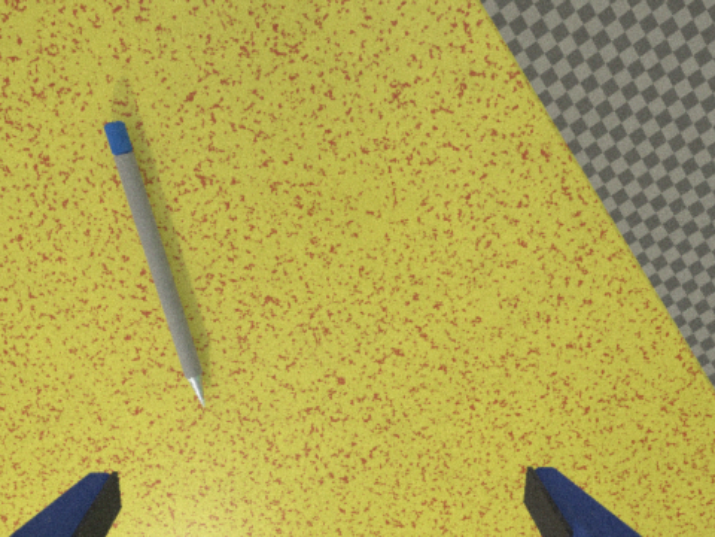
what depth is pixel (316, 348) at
approx. 22.4 cm
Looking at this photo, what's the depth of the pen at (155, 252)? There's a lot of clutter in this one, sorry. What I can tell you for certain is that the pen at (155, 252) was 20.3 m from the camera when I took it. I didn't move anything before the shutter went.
About 20.3 cm, going by the photo. Is 20.3 m a typo?
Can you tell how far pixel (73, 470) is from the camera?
approx. 23.4 cm
